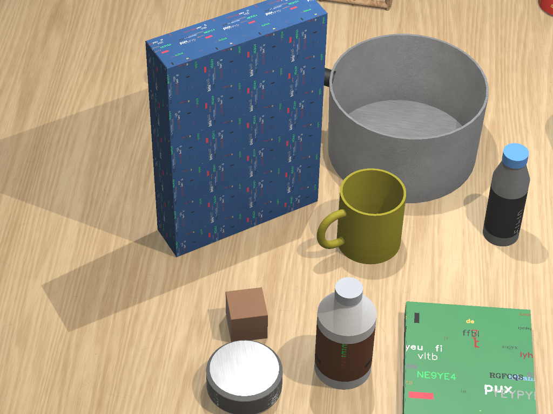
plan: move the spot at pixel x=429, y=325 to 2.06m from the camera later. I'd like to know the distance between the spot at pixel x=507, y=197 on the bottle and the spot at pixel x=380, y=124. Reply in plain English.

~0.27m

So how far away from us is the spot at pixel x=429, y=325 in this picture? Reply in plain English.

It's about 1.66m away.

